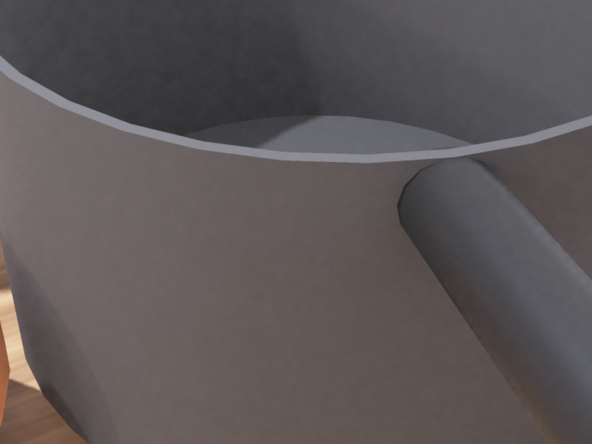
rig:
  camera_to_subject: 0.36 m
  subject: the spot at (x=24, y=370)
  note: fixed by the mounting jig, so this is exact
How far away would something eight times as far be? That comes to 2.88 m.
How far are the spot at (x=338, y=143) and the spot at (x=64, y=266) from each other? Straight-line distance, the spot at (x=338, y=143) to the spot at (x=64, y=266): 0.18 m.
